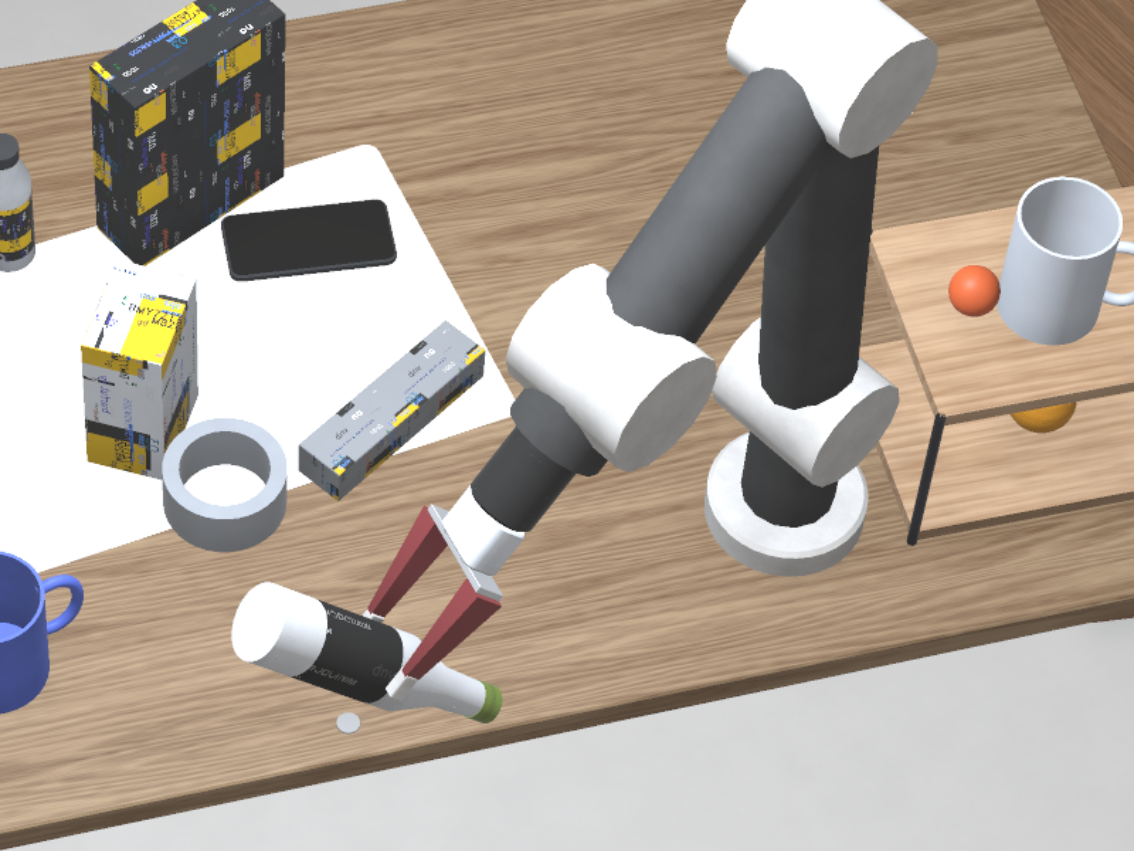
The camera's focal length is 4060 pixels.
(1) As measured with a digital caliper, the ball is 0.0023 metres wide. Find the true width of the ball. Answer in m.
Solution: I think there's been a mix-up: it looks like 0.04 metres, not 0.0023 metres.
